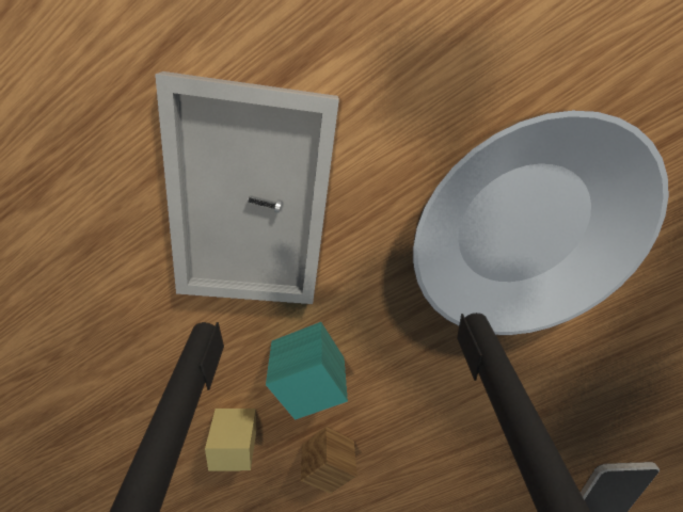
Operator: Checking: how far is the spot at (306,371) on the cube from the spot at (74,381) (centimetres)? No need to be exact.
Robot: 20 centimeters.
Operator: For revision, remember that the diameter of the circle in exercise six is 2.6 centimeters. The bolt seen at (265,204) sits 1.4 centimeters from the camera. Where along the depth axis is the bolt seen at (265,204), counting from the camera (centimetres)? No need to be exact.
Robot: It looks closer to 23 centimeters, so I'd double-check that 1.4 centimeters.
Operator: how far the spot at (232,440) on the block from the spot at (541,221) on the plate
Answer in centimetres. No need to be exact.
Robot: 28 centimeters.
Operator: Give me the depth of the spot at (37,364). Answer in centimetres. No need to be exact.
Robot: 30 centimeters.
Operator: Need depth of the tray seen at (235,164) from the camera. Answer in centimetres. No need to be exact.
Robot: 22 centimeters.
